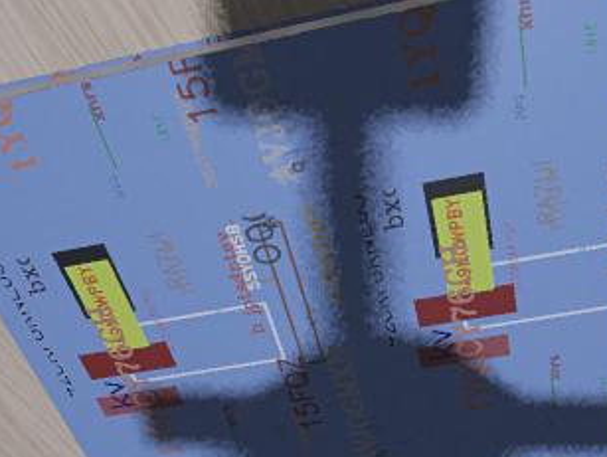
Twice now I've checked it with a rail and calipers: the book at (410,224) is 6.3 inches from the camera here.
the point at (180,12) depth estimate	7 inches
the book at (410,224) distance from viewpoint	6.3 inches
